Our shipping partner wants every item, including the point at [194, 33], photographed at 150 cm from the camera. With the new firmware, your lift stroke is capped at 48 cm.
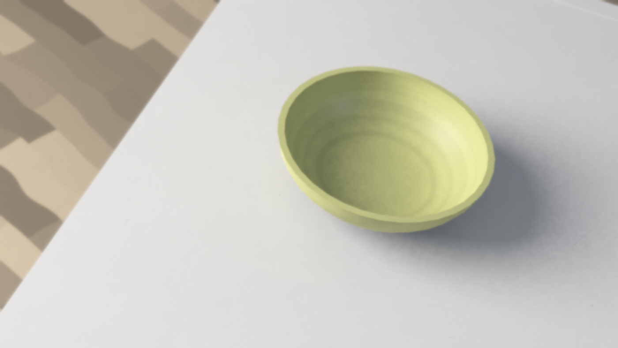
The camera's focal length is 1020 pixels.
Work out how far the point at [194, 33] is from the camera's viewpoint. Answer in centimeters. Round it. 131 cm
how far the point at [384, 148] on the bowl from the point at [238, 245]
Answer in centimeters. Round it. 9 cm
